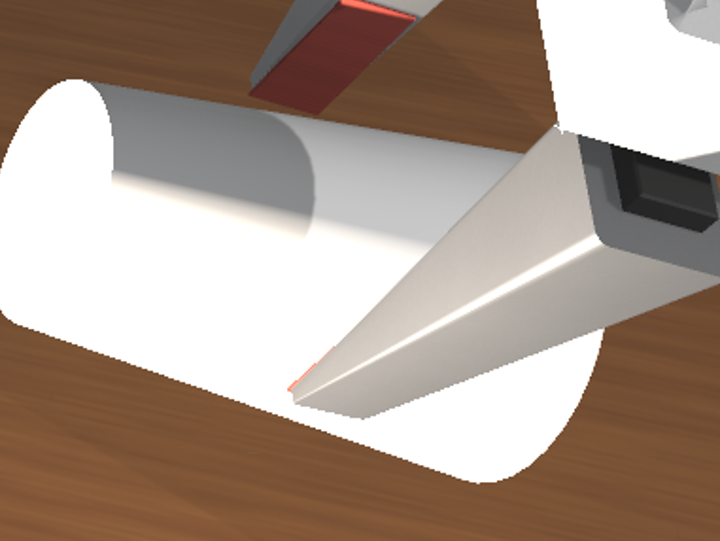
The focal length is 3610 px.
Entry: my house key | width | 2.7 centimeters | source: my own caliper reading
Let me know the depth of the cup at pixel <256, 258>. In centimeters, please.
71.7 centimetres.
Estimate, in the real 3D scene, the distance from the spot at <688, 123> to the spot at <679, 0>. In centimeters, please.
3 centimetres.
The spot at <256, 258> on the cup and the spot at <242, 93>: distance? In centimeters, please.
70.6 centimetres.
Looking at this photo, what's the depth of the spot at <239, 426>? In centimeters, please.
126.9 centimetres.
